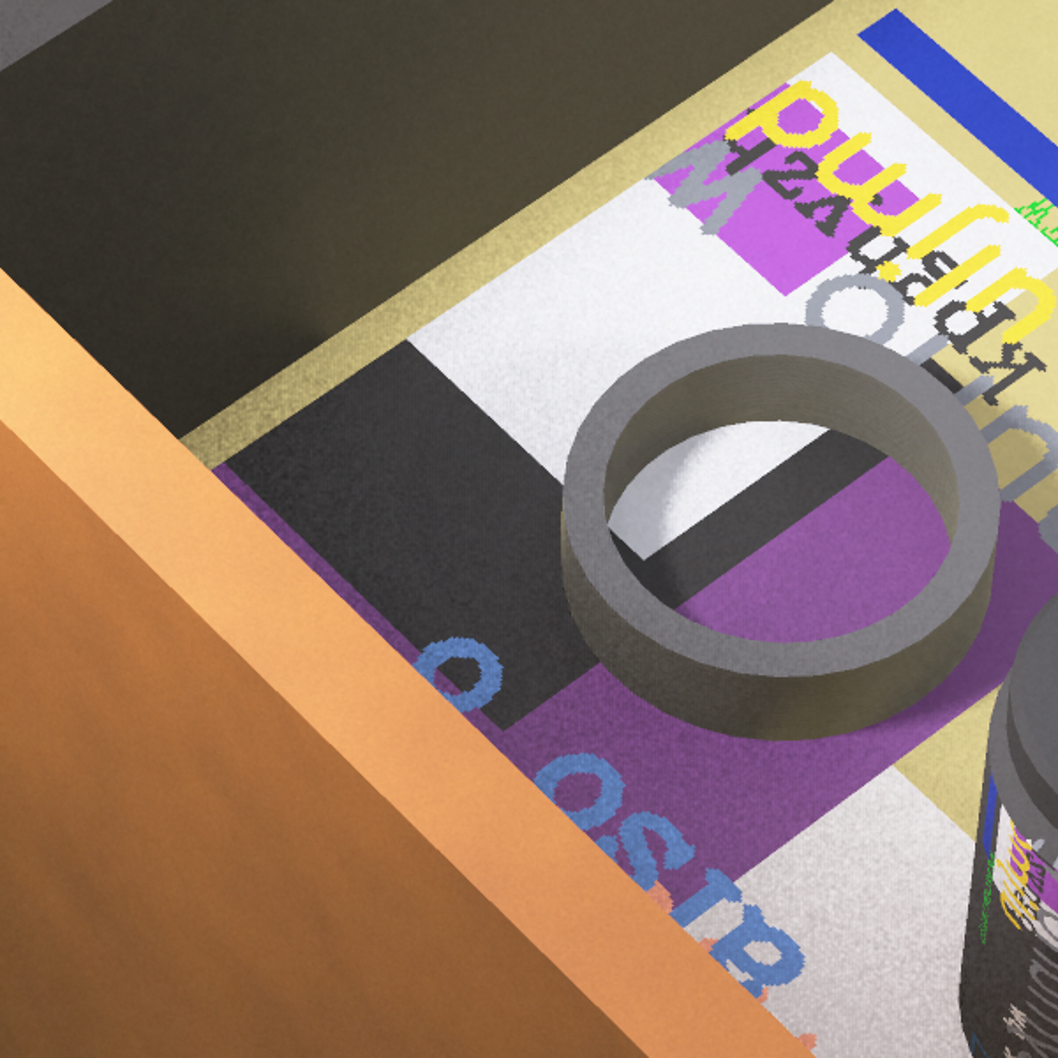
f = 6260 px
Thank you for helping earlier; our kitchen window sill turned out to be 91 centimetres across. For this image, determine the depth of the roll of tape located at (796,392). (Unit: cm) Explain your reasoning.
Actual size ≈ 9.2 cm
Opposite edges: (563, 531), (997, 531)
Size in the image = 997 - 563 = 434 px
Distance = focal length × actual size / size in the image = 6260 × 9.2 / 434 = 132.7 cm
